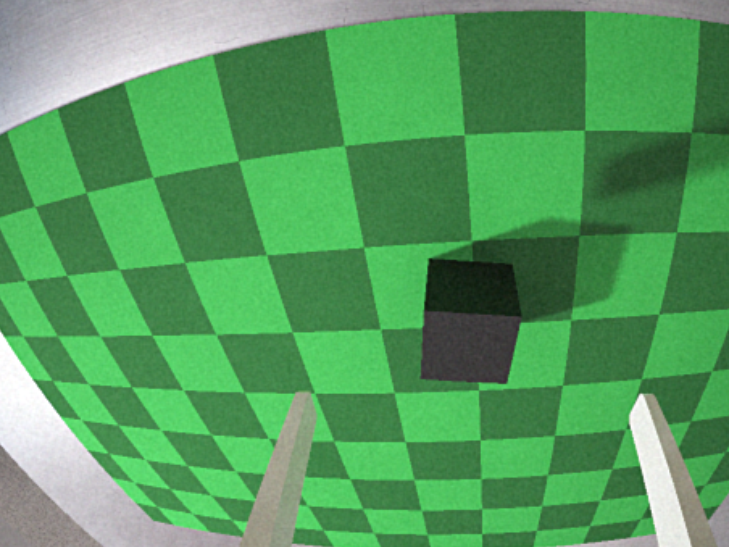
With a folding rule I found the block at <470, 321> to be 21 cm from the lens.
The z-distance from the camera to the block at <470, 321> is 21 cm.
